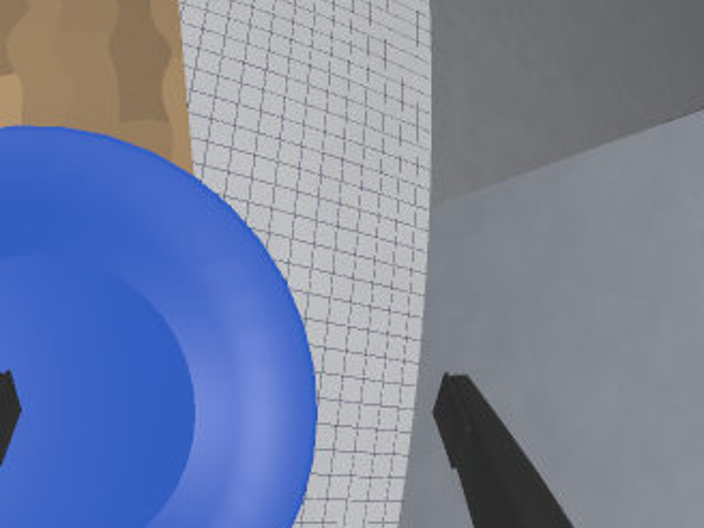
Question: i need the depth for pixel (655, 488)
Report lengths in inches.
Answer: 18.9 inches

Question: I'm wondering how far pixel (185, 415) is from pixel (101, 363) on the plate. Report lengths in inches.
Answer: 1.7 inches

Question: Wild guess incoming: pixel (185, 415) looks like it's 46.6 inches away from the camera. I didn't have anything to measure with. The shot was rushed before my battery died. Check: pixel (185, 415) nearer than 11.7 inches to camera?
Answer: Yes

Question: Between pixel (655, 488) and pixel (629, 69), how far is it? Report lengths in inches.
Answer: 71.4 inches

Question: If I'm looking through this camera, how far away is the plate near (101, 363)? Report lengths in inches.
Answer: 8.9 inches

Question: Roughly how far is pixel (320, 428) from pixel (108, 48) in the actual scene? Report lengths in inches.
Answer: 8.3 inches

